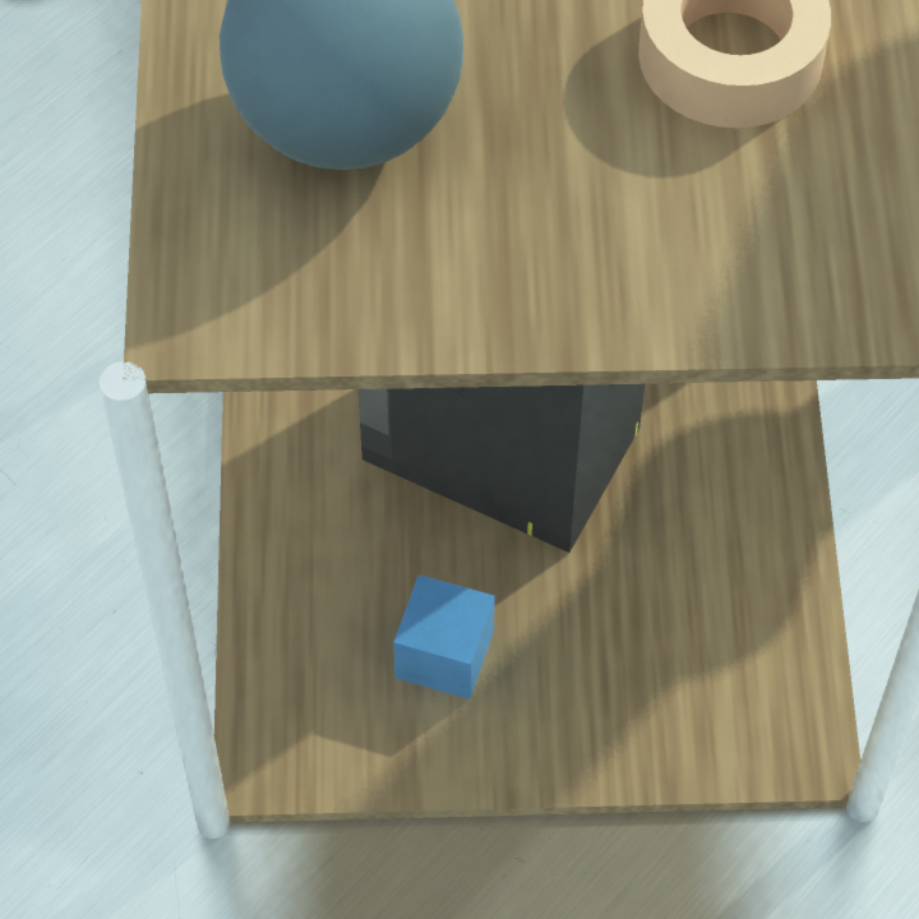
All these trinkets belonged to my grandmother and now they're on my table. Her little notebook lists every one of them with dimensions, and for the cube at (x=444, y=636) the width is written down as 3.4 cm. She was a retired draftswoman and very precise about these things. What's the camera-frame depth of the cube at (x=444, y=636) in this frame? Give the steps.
Physical size = 3.4 cm, as given
Edges: (401, 624), (487, 649)
Size in pixels = sqrt((487 - 401)^2 + (649 - 624)^2) = 90 px
Focal length: about 2550 px
Distance = focal length * physical size / size in pixels = 2550 * 3.4 / 90 = 96.3 cm
